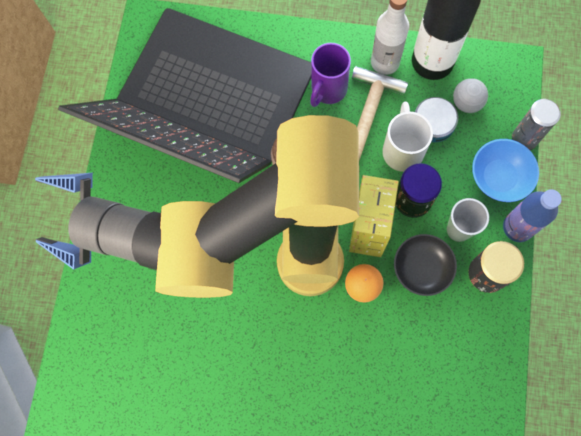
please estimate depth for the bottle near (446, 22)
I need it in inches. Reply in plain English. The camera sees the bottle near (446, 22) at a depth of 46.3 inches.
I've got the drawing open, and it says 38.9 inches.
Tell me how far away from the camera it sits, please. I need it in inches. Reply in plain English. The camera is separated from the bottle near (446, 22) by 38.9 inches.
